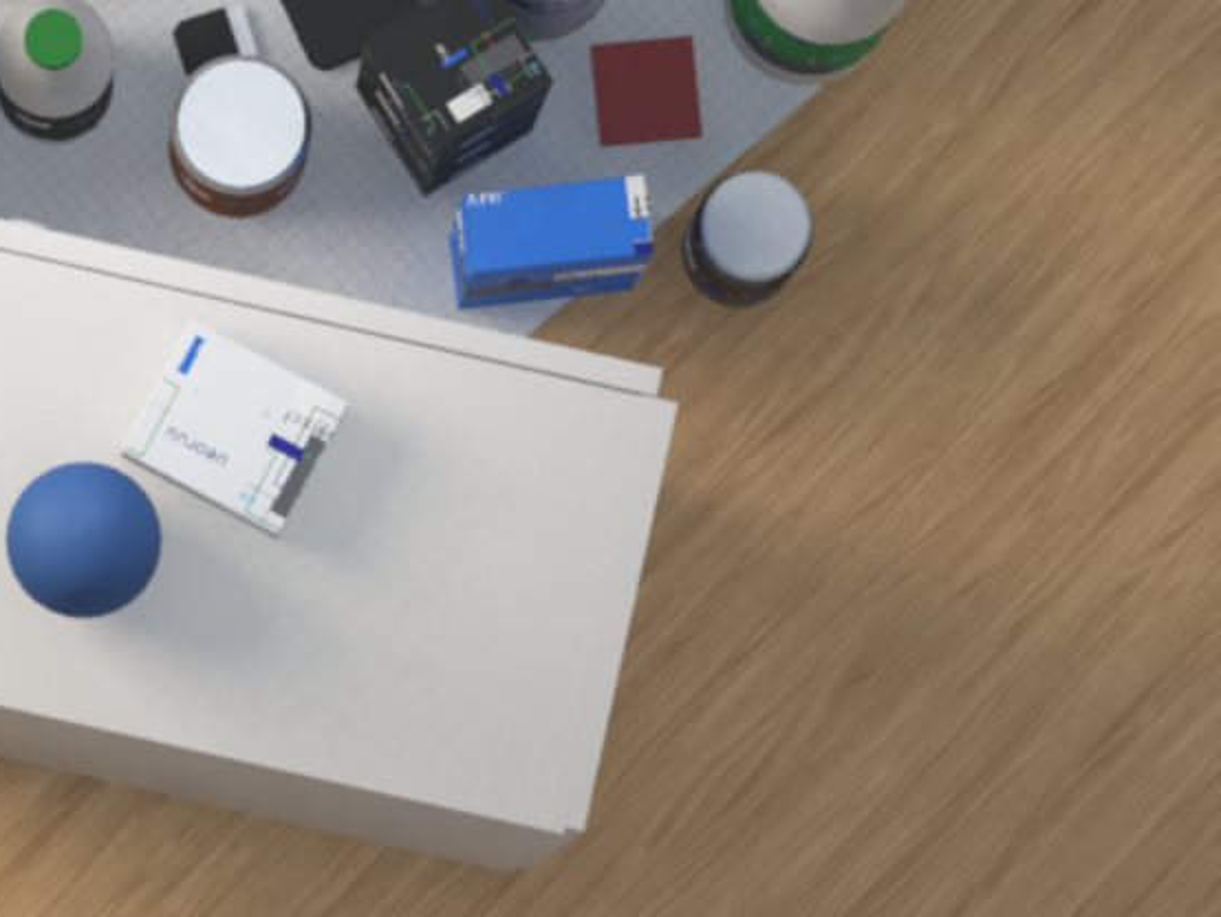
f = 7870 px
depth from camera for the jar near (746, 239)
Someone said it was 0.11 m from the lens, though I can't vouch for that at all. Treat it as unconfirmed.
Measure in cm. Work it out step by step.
True span: about 5.9 cm
Edge pixels: (701, 205), (793, 273)
Span in the image = sqrt((793 - 701)^2 + (273 - 205)^2) = 114 px
Depth = focal length * true span / span in the image = 7870 * 5.9 / 114 = 407.3 cm
